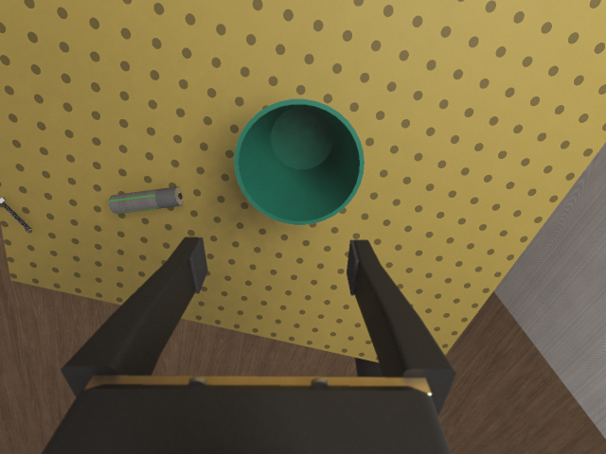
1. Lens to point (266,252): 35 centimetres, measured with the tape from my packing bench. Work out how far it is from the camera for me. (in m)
0.35 meters
